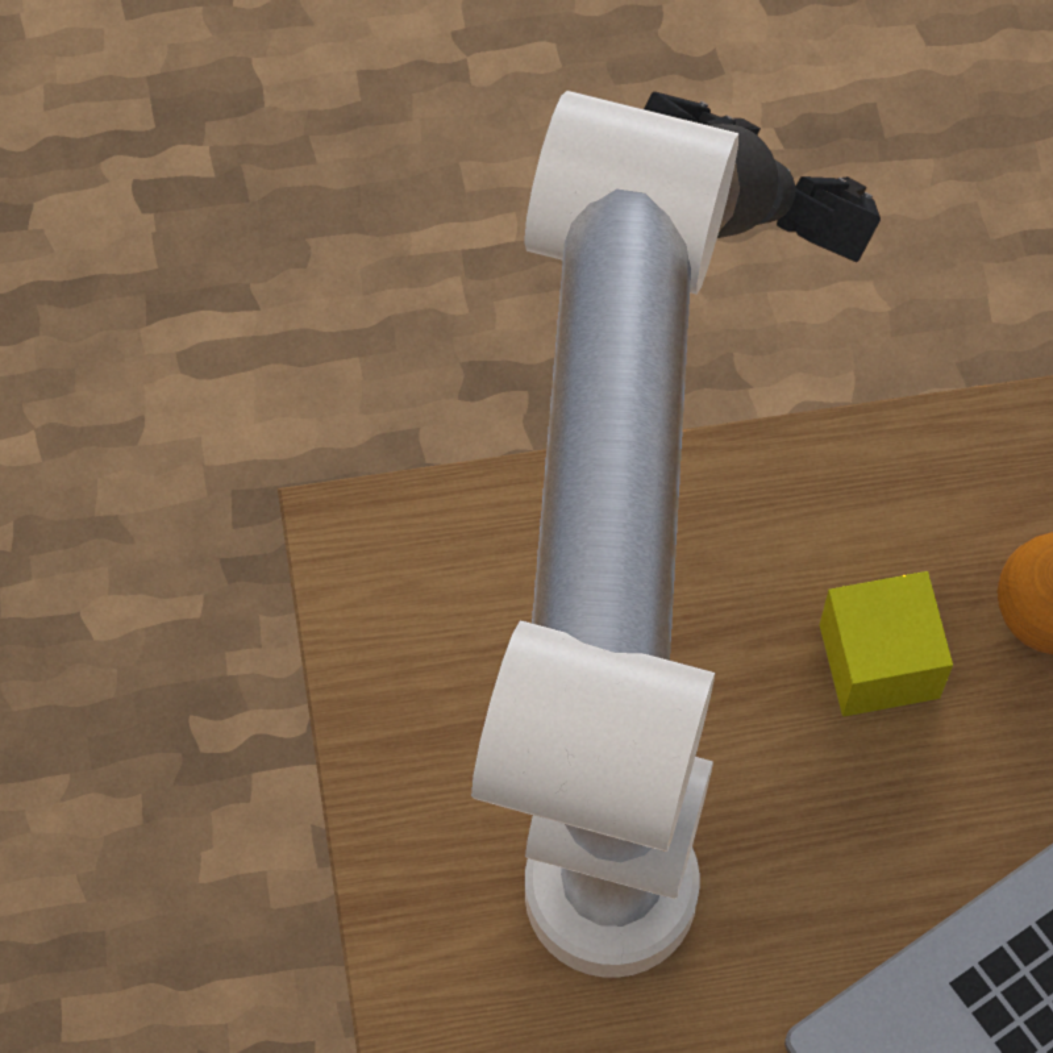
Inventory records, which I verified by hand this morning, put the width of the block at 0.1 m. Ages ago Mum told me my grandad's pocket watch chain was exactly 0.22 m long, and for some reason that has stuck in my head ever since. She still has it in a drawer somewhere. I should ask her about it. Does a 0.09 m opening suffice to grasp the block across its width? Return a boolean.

False

